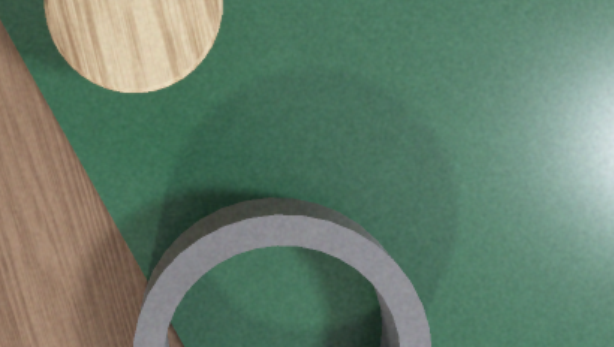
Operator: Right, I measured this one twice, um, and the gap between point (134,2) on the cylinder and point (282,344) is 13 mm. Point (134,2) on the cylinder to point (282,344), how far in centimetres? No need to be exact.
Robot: That 13 mm doesn't fit this picture. I'd estimate 13 centimeters.
